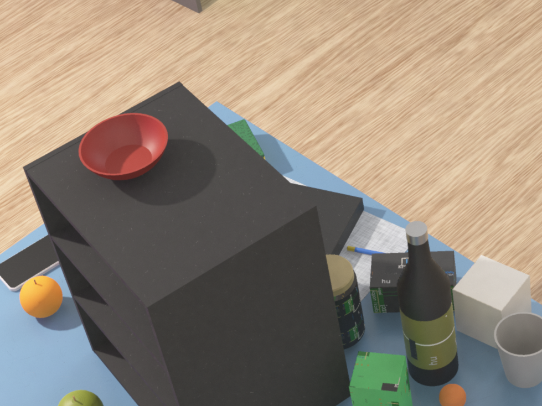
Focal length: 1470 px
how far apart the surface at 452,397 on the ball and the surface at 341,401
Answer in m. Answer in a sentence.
The vector from the surface at 452,397 on the ball to the surface at 341,401 has a length of 0.17 m.
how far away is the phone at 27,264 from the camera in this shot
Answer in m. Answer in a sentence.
The phone at 27,264 has a depth from the camera of 2.49 m.
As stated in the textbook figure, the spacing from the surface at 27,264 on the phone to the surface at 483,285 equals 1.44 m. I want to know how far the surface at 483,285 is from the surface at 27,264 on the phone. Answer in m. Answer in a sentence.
The direct distance between the surface at 27,264 on the phone and the surface at 483,285 works out to 1.44 m.
